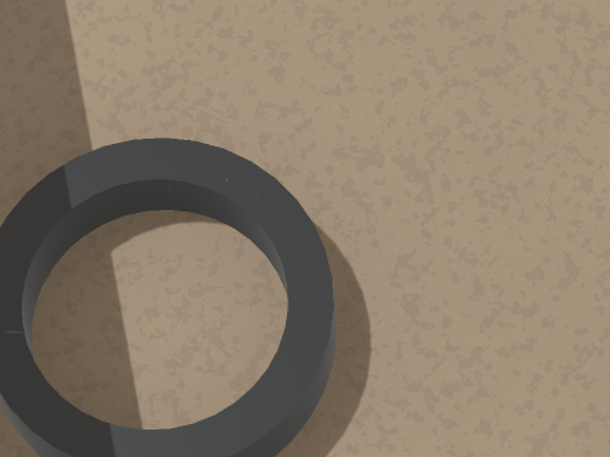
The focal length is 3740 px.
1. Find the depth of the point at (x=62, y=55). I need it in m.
1.119 metres.
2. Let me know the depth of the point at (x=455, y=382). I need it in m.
1.076 metres.
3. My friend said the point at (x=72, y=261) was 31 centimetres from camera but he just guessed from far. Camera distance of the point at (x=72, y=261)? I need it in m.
1.095 metres.
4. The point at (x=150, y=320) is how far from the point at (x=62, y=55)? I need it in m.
0.089 metres.
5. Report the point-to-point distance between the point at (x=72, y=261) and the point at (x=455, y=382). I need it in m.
0.118 metres.
